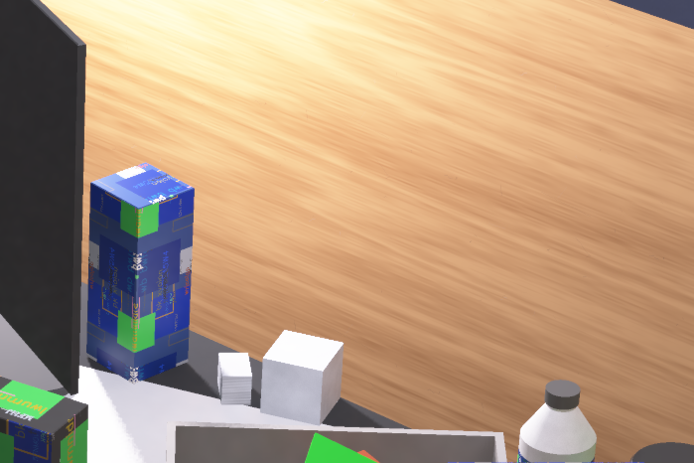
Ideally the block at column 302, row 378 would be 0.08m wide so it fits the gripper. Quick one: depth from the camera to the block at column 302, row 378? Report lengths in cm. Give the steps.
Real span ≈ 7.7 cm
Opposite edges: (262, 369), (340, 386)
Span in the image = √((340 - 262)² + (386 - 369)²) = 80 px
Focal length ≈ 3630 px
Distance from the camera = focal length · real span / span in the image = 3630 · 7.7 / 80 = 349.4 cm
